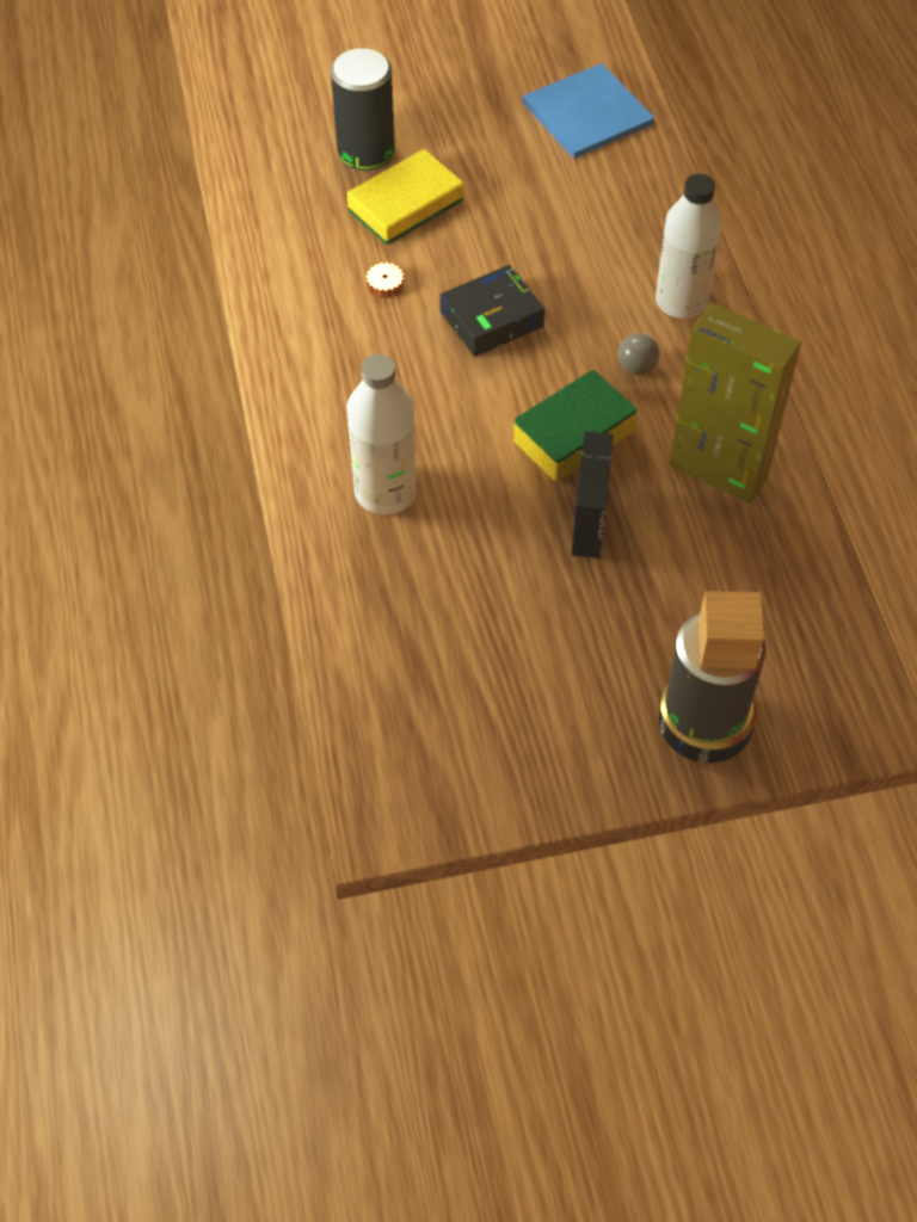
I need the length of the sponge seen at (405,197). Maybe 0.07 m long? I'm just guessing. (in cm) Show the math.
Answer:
Depth ≈ 188.3 cm
Endpoints: (362, 221), (449, 171)
Size in pixels = √((449 − 362)² + (221 − 171)²) = 100 px
Focal length ≈ 1720 px
True size = depth × size in pixels ÷ focal length = 188.3 × 100 ÷ 1720 = 10.9 cm
